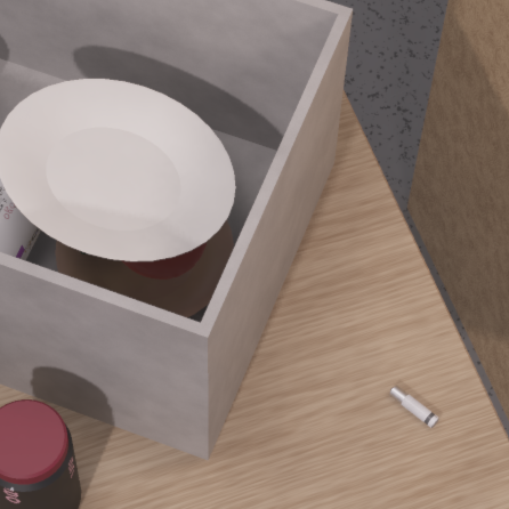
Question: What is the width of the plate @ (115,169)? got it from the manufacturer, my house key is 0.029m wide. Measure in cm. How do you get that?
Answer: Depth: about 129.6 cm
Edges: (2, 126), (228, 213)
Size in pixels = sqrt((228 - 2)^2 + (213 - 126)^2) = 242 px
Focal length: about 1680 px
Real size = depth * size in pixels / focal length = 129.6 * 242 / 1680 = 18.7 cm
